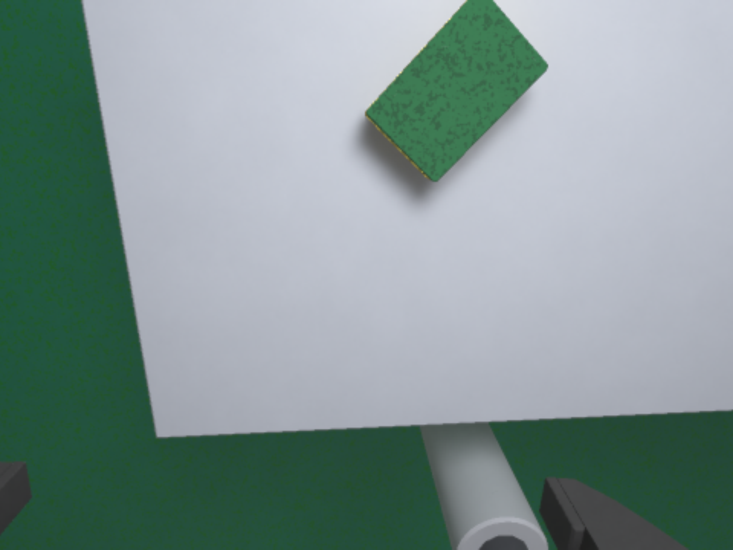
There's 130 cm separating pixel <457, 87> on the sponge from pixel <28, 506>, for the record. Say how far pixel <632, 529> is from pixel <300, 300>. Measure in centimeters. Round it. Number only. 27
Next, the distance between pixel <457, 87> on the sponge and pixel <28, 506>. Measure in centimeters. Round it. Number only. 130
